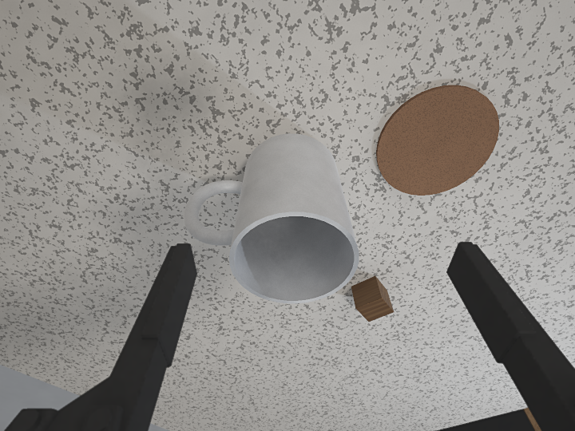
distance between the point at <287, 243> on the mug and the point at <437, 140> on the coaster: 14.4 centimeters.
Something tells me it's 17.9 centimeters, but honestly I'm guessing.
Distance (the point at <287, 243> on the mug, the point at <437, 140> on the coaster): 14.4 centimeters.
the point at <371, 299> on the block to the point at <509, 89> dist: 22 centimeters.
